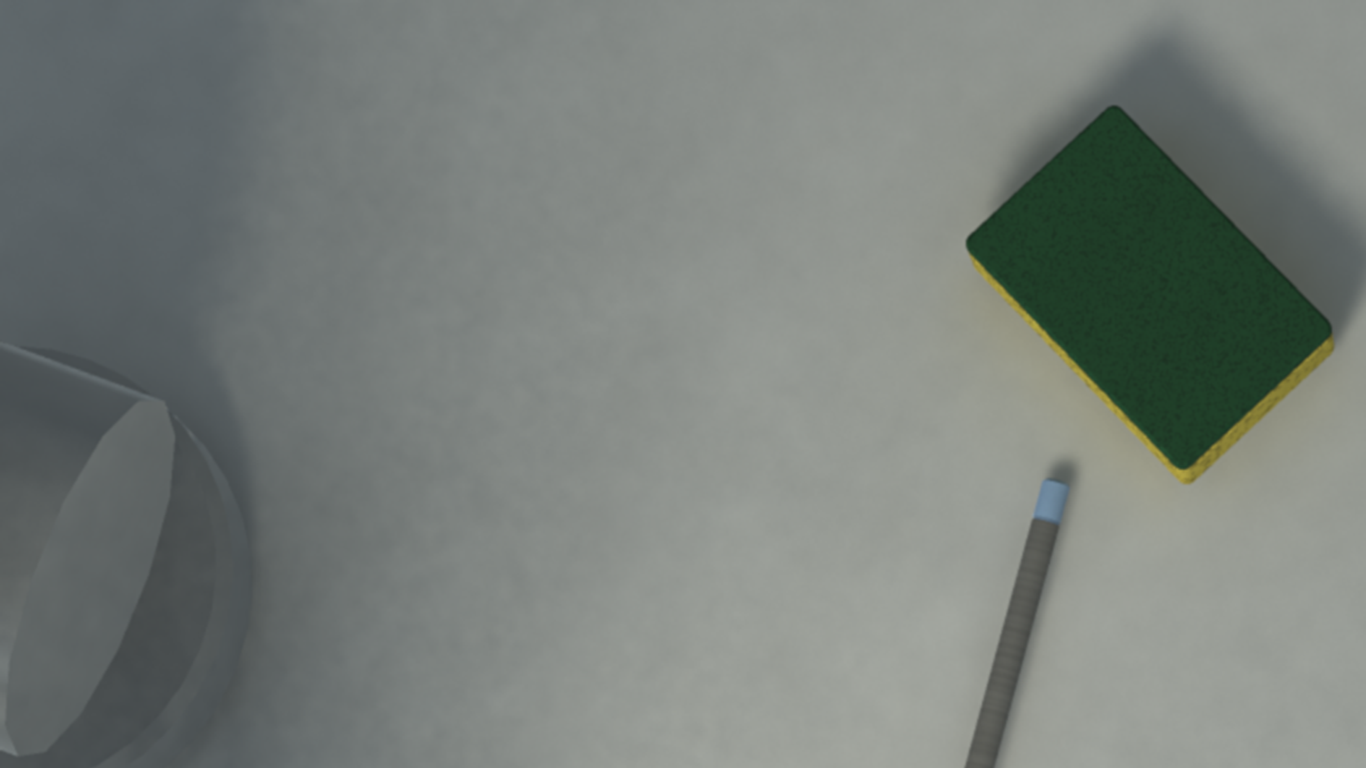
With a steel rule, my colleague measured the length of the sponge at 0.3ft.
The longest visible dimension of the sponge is 0.3ft.
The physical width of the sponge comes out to 0.2ft.
